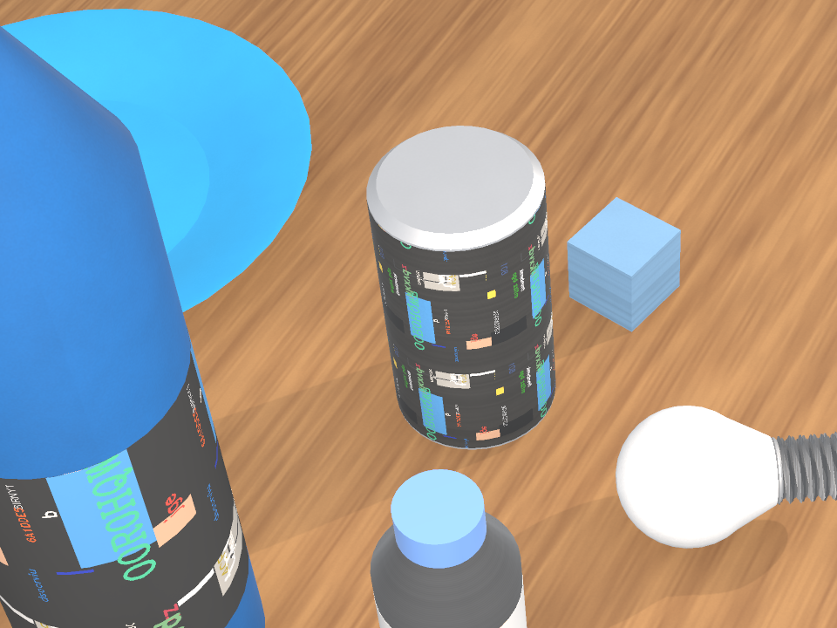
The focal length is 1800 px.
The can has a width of 6 cm.
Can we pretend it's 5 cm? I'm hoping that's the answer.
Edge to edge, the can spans 6 cm.
